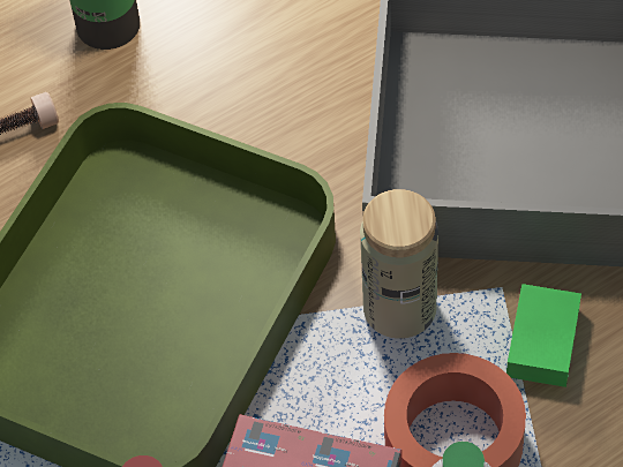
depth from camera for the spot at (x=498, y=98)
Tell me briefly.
1.72 m, roughly.
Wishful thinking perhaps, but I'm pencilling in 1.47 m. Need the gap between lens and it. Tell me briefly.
Estimated at 1.72 m.
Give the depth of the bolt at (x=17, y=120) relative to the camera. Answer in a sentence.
I'd estimate 1.71 m.
